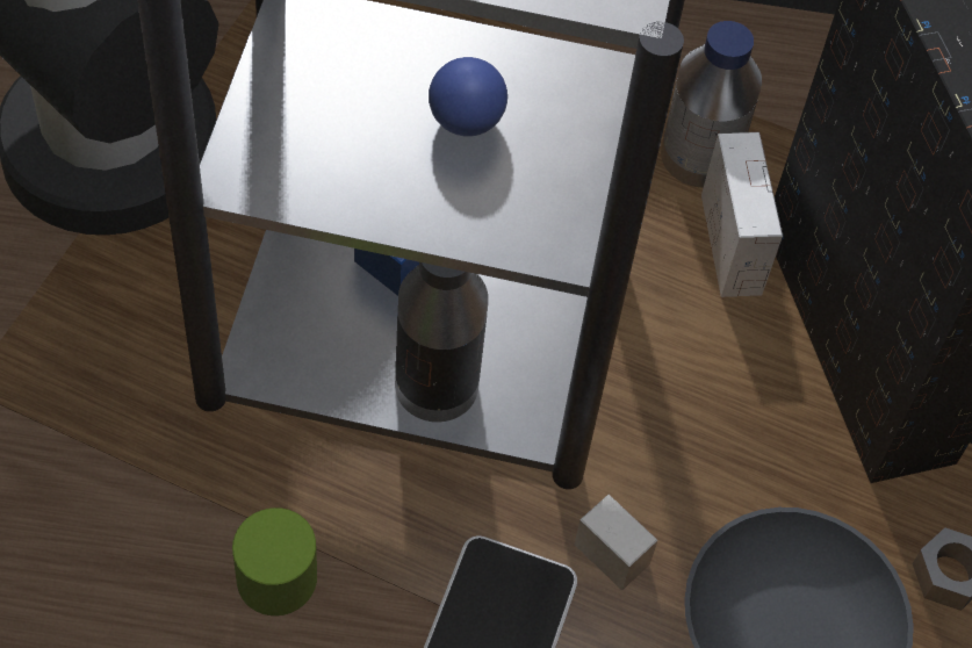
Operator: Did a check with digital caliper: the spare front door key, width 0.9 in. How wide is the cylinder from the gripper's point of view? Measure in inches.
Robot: 1.8
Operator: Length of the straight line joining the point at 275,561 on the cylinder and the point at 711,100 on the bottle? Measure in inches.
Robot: 15.8
